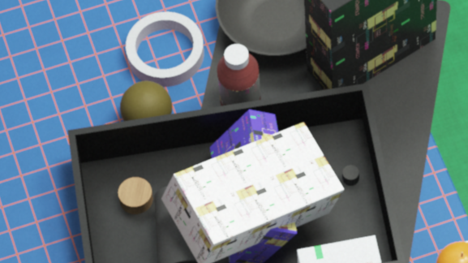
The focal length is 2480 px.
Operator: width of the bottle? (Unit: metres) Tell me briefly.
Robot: Maybe 0.05m.
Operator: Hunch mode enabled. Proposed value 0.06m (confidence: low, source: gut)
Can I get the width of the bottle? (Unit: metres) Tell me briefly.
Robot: That'd be about 0.05m.
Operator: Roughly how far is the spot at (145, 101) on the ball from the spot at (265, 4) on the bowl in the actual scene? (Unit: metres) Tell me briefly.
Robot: About 0.24m apart.
